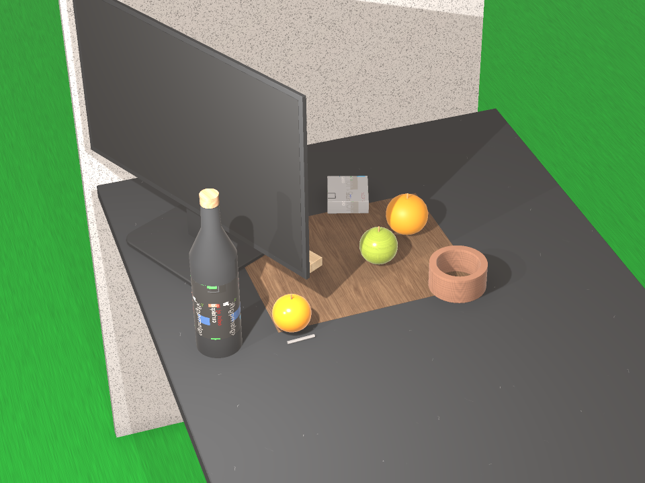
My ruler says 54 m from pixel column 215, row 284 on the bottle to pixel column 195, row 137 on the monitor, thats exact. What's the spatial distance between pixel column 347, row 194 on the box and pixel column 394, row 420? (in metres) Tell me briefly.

Approximately 0.58 m.

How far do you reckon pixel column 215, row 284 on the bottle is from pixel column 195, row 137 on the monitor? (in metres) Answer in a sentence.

I think there's been a mix-up: it looks like 0.3 m, not 54 m.

